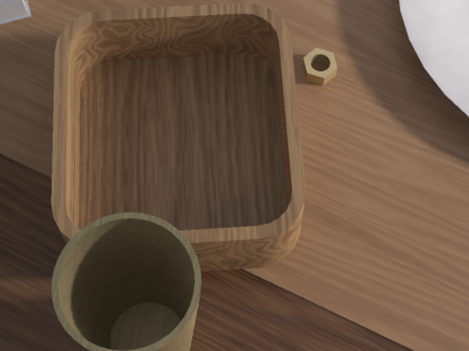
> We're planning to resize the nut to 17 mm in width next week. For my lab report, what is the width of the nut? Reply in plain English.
In reality, the nut is 22 mm wide.
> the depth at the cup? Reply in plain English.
The distance from the camera to the cup is 534 mm.
